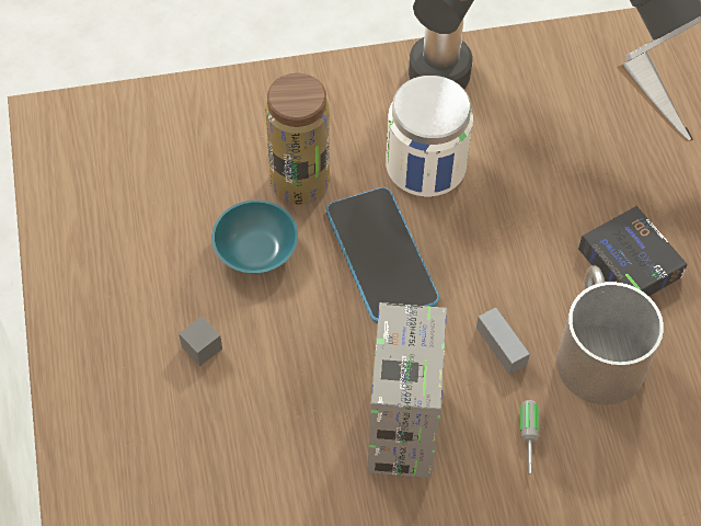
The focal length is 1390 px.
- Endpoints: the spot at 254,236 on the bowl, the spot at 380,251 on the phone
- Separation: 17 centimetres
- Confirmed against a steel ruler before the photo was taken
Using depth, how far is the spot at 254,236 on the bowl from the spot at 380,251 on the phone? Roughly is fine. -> 17 centimetres
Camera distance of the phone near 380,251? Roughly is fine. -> 184 centimetres
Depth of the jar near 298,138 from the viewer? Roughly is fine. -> 175 centimetres
